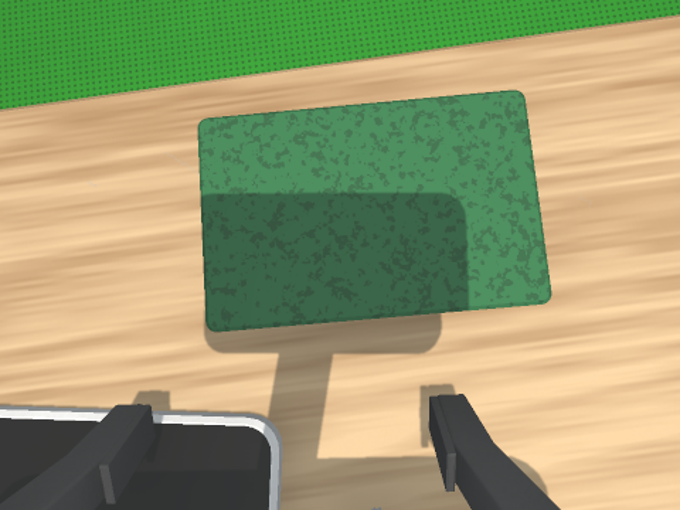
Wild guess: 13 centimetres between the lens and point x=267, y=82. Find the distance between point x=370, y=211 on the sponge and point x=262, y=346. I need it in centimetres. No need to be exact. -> 6 centimetres
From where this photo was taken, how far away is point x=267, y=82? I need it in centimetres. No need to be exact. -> 16 centimetres
